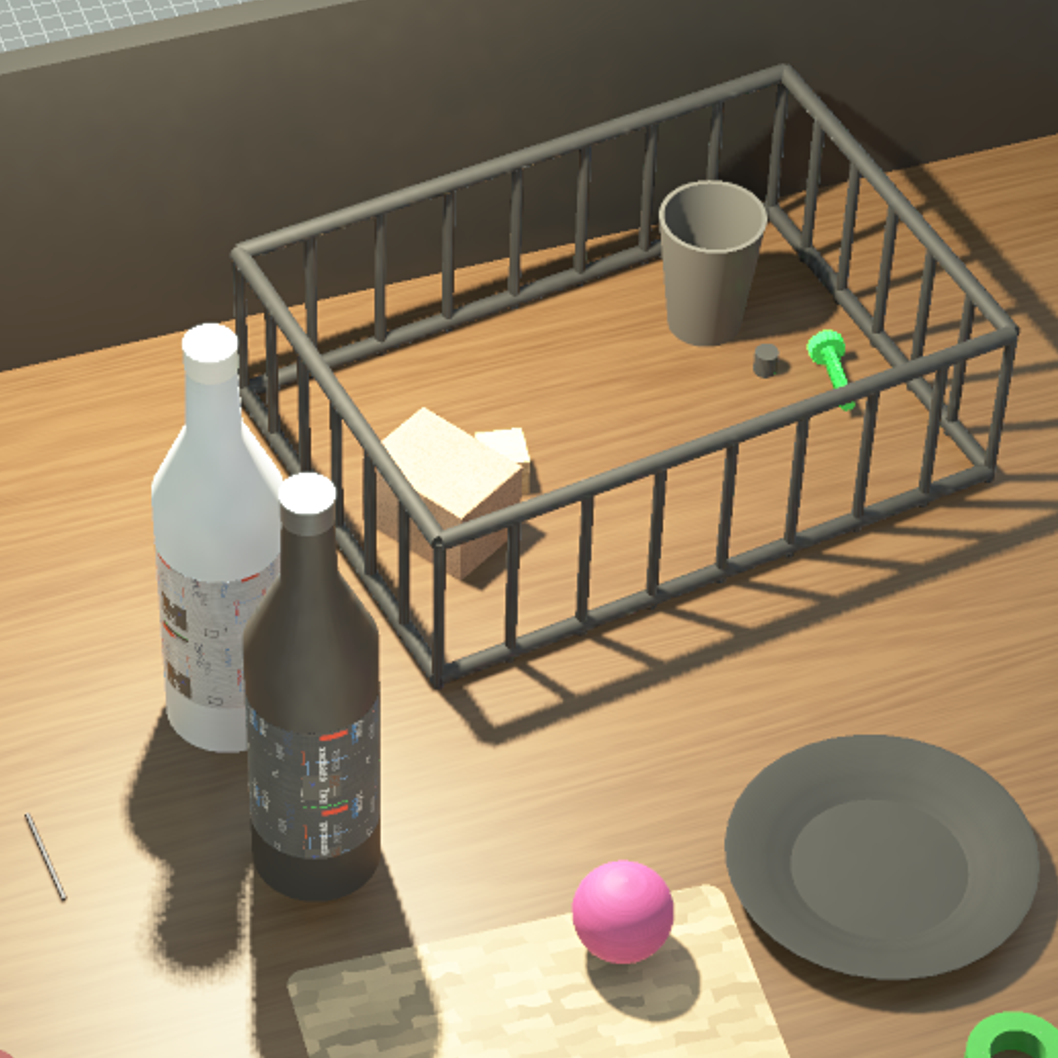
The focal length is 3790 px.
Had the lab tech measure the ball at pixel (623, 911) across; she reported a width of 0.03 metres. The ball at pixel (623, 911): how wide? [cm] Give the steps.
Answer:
Physical size = 3.0 cm (given)
So the width is 3.0 cm.
